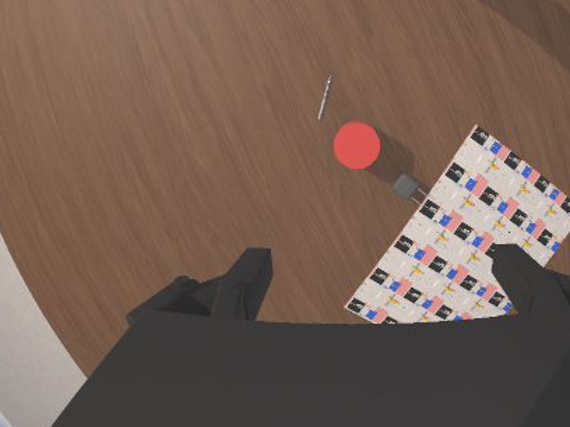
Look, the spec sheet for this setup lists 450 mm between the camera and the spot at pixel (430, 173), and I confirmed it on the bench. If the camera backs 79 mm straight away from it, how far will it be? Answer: Going by the figure you gave, it's 529 mm.
